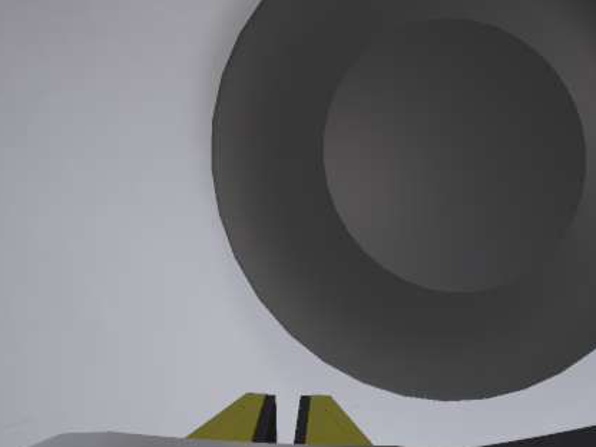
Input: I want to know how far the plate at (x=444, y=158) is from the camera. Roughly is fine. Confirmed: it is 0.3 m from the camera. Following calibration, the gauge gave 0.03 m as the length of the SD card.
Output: 0.3 m
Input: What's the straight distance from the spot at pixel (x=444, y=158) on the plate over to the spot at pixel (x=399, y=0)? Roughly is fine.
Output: approx. 0.09 m
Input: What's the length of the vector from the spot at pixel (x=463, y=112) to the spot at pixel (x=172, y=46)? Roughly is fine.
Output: approx. 0.16 m
